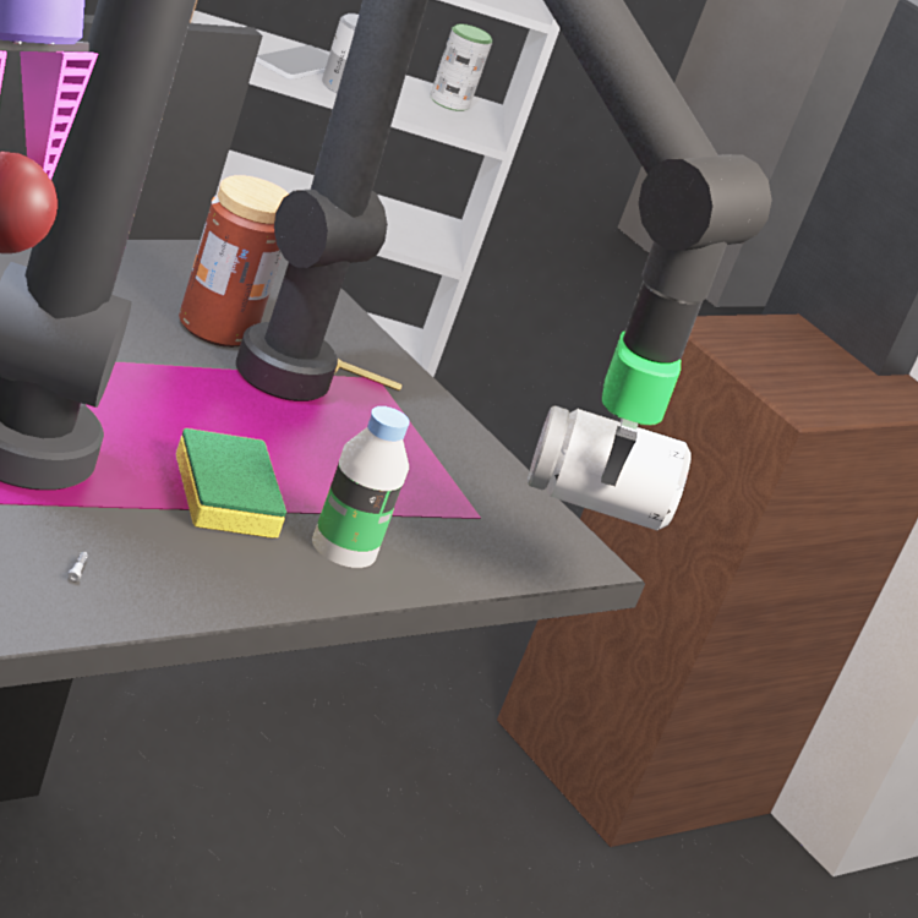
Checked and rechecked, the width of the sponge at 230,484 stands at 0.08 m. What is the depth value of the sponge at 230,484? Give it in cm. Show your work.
Actual size: about 8.0 cm, as given
Edges: (181, 476), (279, 490)
Size in the image = sqrt((279 - 181)^2 + (490 - 476)^2) = 99 px
Focal length: about 2220 px
Depth = focal length * actual size / size in the image = 2220 * 8.0 / 99 = 179.4 cm
